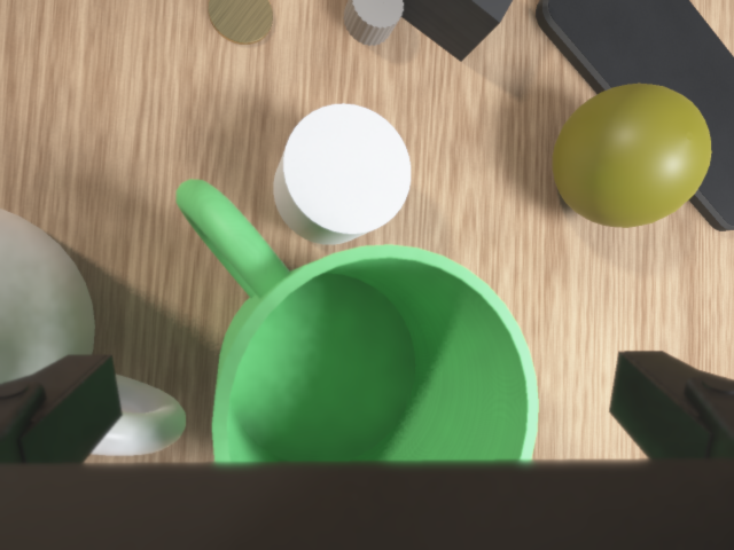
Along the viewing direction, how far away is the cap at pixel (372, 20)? 18.8 centimeters.
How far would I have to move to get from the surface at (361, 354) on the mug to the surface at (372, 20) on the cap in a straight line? 12.9 centimeters.
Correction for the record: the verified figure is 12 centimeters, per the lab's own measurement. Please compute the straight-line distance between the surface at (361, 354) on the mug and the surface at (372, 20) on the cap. 12 centimeters.
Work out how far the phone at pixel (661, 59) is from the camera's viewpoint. 21.8 centimeters.
